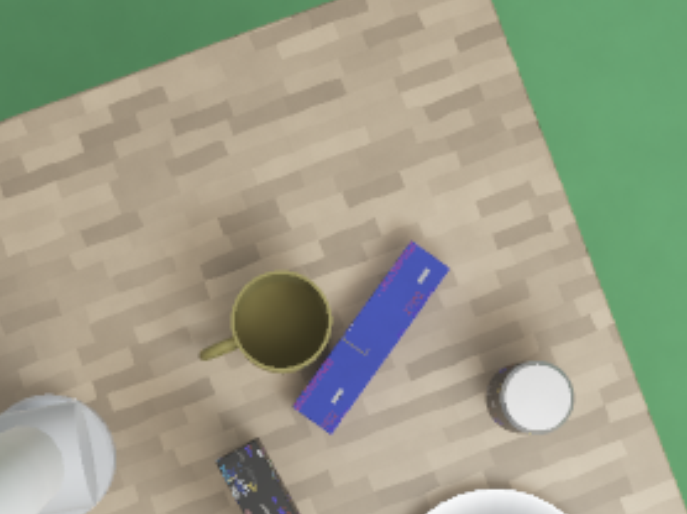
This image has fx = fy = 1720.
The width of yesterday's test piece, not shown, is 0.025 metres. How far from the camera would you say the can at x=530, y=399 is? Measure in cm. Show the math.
Physical size ~ 7.5 cm
Opposite edges: (488, 397), (572, 397)
Apparent size = 572 - 488 = 84 px
Distance = focal length * physical size / apparent size = 1720 * 7.5 / 84 = 153.6 cm
